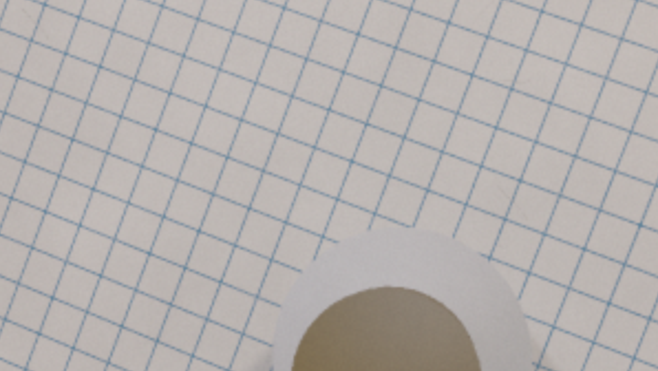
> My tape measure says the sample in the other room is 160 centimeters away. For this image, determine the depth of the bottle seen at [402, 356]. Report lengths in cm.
14
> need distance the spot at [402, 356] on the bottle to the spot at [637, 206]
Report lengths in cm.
16
